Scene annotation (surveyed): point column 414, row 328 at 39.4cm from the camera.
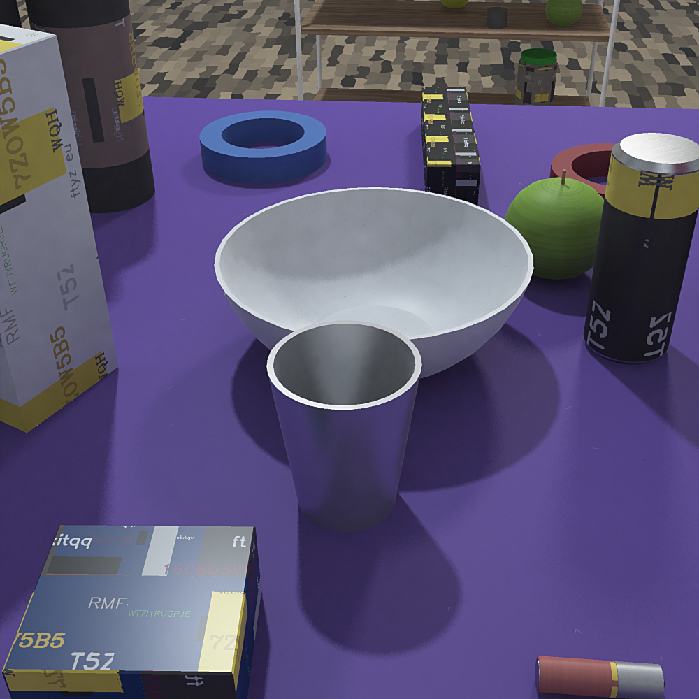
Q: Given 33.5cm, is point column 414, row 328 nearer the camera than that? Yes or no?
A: No.
